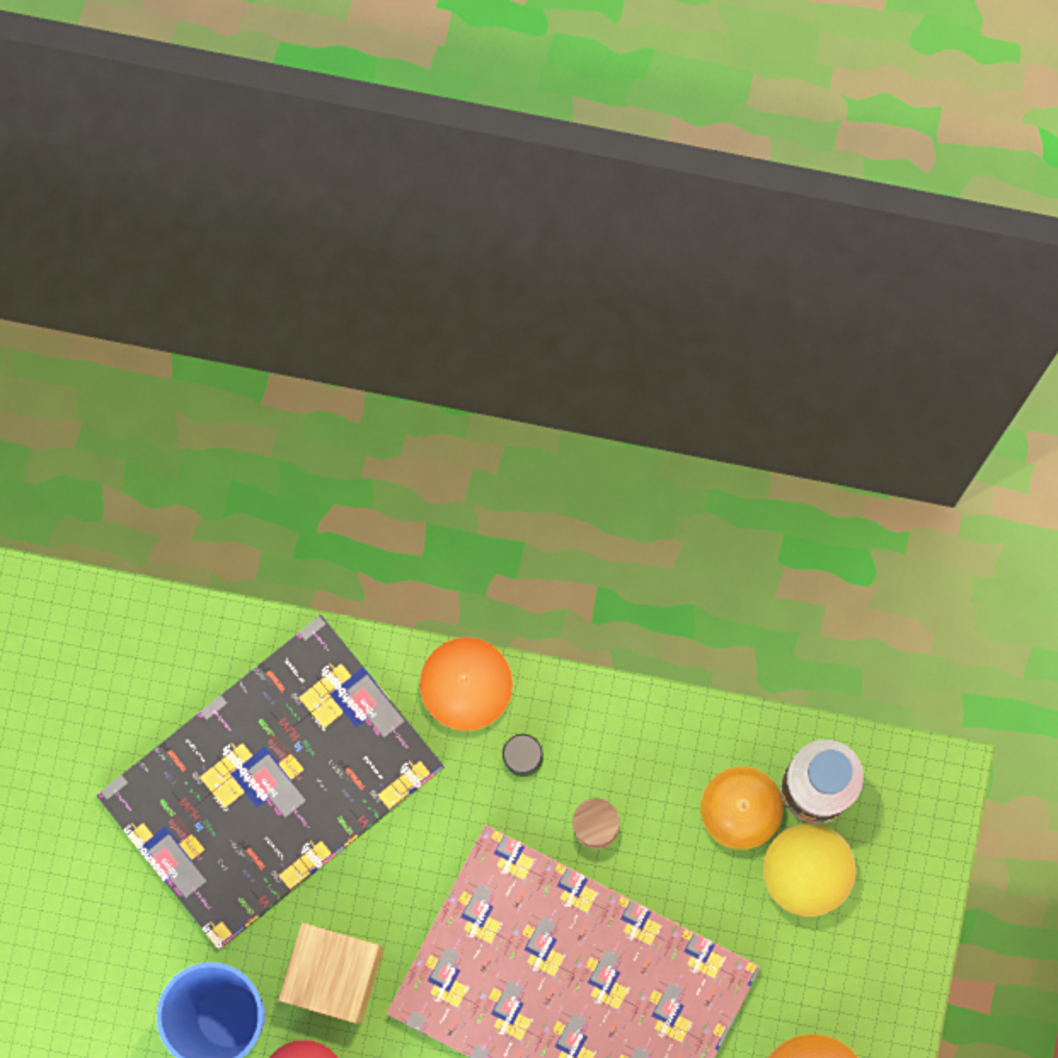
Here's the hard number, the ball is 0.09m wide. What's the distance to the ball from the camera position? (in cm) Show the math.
Real size ≈ 9.0 cm, as given
Edge pixels: (764, 869), (854, 869)
Size in the image = 854 - 764 = 90 px
Focal length ≈ 3040 px
Depth = focal length · real size / size in the image = 3040 · 9.0 / 90 = 304.0 cm
